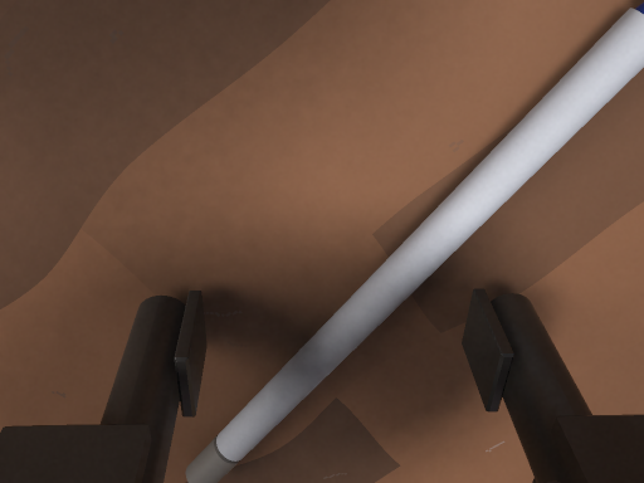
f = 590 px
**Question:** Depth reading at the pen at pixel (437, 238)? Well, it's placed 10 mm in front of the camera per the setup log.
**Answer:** It looks closer to 10.4 cm, so I'd double-check that 10 mm.

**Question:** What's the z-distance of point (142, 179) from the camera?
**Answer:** 10.1 cm or so.

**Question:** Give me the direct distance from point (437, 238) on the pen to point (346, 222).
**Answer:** That's roughly 1.7 cm.

